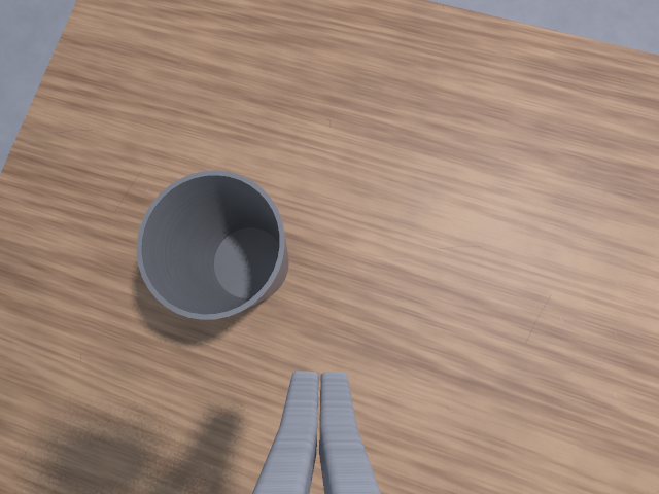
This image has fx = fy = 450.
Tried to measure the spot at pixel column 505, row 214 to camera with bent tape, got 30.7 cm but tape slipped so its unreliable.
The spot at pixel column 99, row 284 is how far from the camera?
Approx. 35.6 cm
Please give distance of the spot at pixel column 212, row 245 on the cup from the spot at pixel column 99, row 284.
Approx. 10 cm
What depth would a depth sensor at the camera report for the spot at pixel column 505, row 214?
Approx. 34.1 cm
